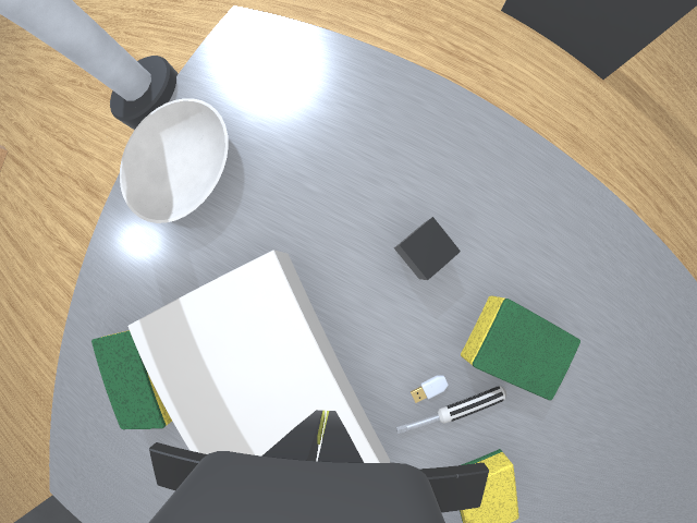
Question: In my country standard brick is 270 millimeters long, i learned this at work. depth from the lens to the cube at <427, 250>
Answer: 249 millimeters.

